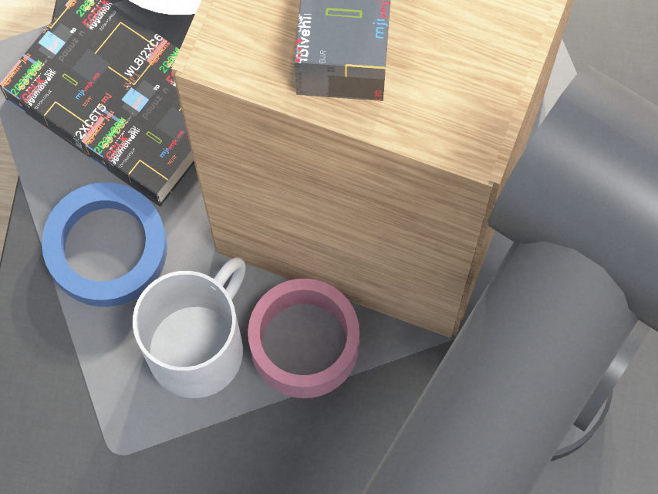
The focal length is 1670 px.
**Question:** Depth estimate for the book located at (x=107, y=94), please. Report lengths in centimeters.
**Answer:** Roughly 152.4 centimetres

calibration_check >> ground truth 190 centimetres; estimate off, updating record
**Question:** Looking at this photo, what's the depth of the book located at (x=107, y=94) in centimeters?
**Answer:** 190 centimetres

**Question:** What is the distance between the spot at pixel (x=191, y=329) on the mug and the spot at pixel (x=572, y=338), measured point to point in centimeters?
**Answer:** Roughly 81 centimetres

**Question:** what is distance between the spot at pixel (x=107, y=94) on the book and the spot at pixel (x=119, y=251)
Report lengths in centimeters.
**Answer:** Roughly 17.8 centimetres

